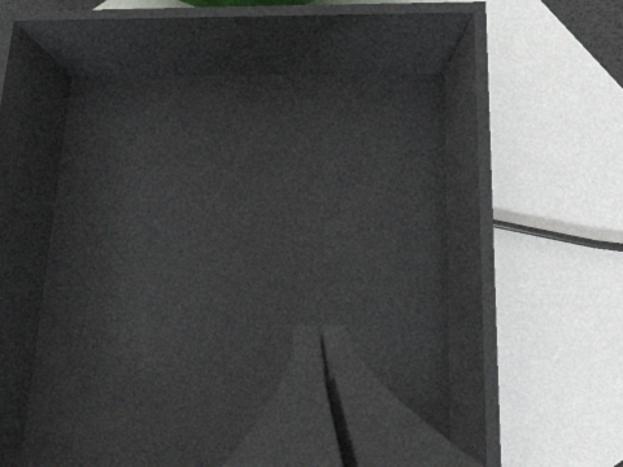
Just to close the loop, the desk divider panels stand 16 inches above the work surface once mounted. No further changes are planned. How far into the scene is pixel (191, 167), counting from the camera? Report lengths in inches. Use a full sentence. The camera depth at pixel (191, 167) is 9 inches.
